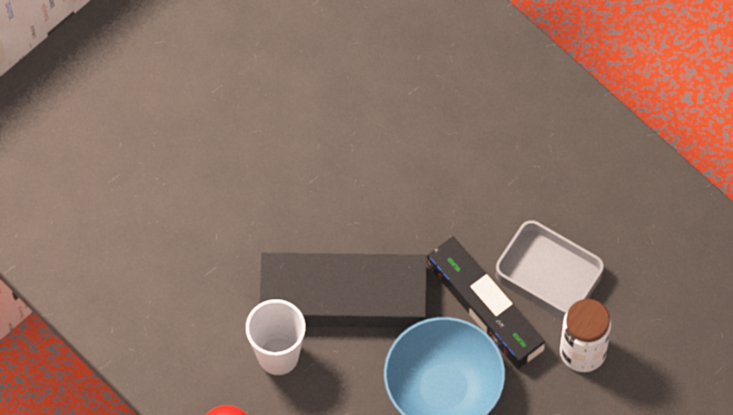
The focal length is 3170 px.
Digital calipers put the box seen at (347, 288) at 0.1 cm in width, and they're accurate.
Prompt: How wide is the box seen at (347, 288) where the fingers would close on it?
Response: Roughly 0.1 metres. The 0.1 cm figure must have the wrong number or unit.

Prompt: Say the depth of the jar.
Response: The depth is 4.15 metres.

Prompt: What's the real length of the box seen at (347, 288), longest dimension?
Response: 0.22 metres or so.

